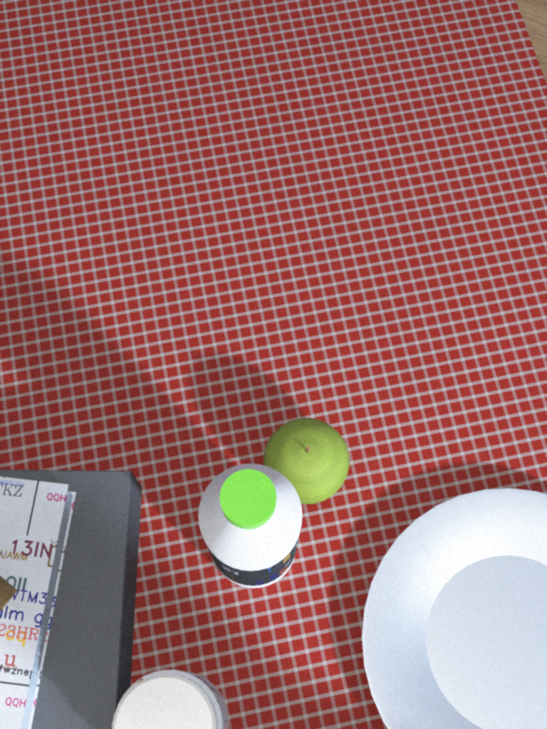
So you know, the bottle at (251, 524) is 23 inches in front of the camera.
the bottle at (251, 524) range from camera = 23 inches.
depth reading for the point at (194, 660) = 30 inches.
